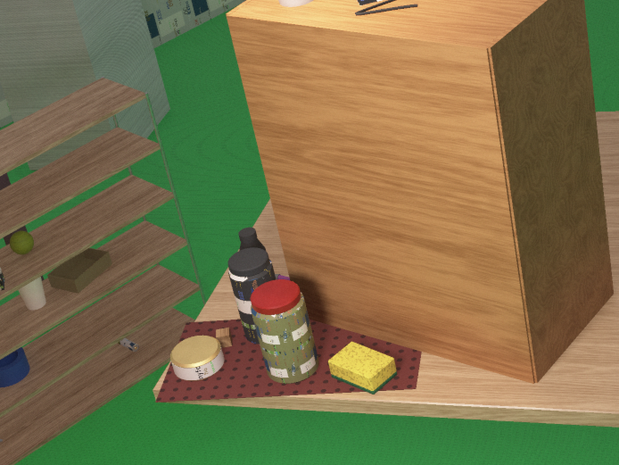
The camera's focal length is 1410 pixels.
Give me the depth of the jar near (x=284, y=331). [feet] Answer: 7.1 feet
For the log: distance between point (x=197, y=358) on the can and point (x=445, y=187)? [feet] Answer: 1.7 feet
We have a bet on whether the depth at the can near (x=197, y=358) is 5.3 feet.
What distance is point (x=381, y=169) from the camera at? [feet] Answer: 6.8 feet
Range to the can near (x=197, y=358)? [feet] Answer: 7.5 feet
